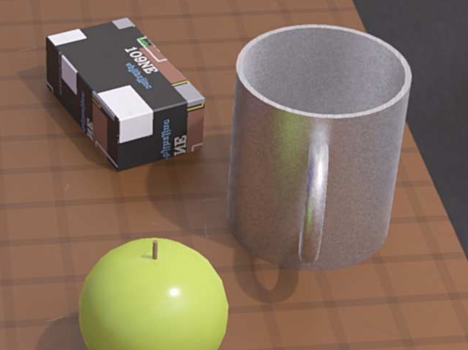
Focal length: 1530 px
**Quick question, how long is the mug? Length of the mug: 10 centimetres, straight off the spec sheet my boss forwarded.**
10 centimetres

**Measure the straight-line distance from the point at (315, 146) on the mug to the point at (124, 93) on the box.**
12.1 centimetres

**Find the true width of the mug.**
6.6 centimetres

